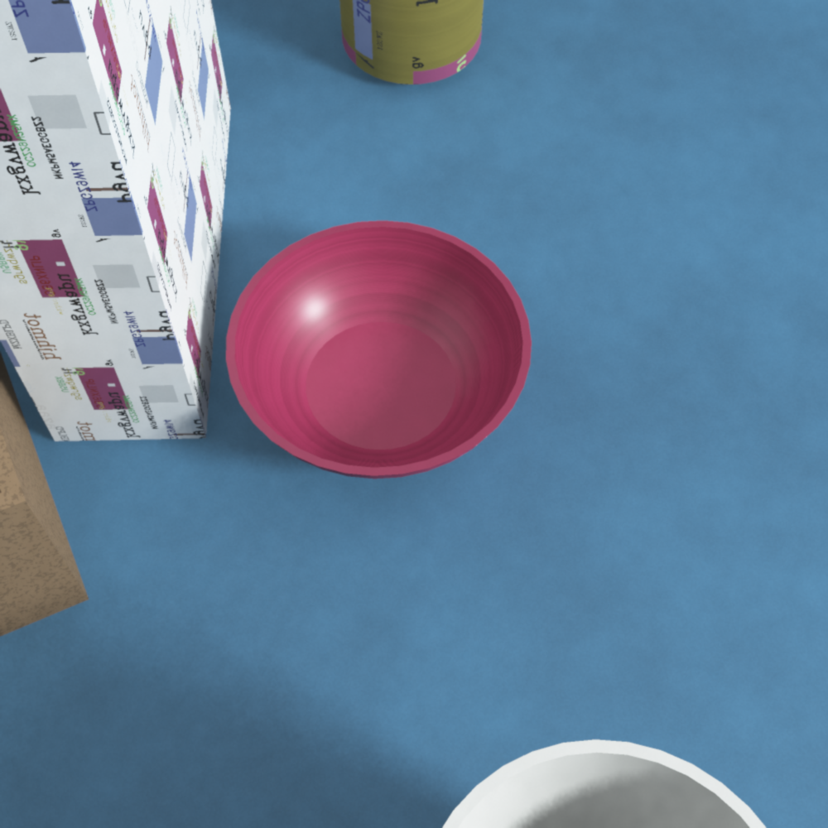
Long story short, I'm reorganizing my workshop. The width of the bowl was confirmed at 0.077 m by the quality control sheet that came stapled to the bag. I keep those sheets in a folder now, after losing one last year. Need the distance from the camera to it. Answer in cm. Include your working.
Physical size = 7.7 cm (given)
Edge pixels: (226, 349), (530, 349)
Size in the image = 530 - 226 = 304 px
Focal length ≈ 1180 px
Depth = focal length * physical size / size in the image = 1180 * 7.7 / 304 = 29.9 cm
